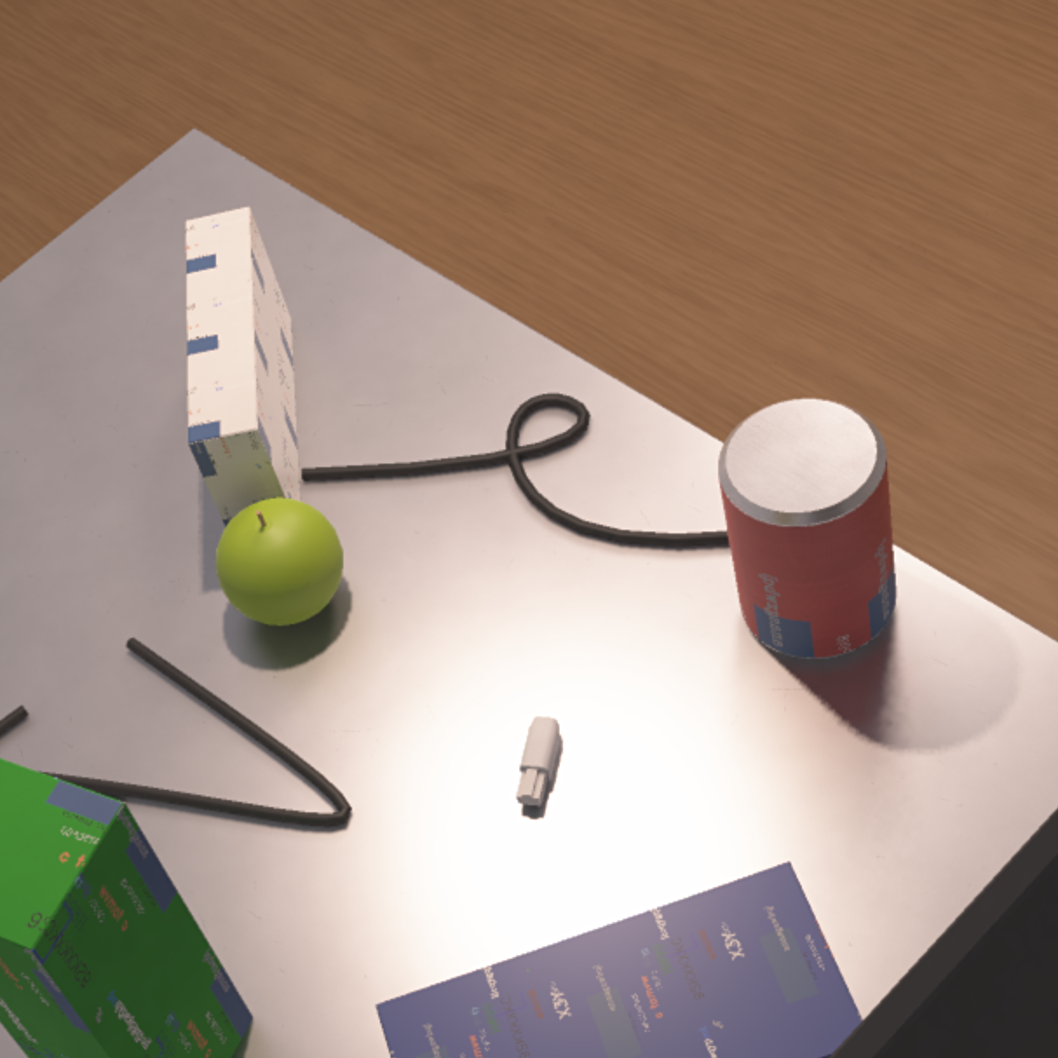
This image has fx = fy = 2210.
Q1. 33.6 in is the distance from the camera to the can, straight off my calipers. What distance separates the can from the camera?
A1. 33.6 in.

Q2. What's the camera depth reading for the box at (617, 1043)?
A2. 31.9 in.

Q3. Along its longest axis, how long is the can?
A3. 4.3 in.

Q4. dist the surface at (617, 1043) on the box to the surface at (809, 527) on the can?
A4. 8.3 in.

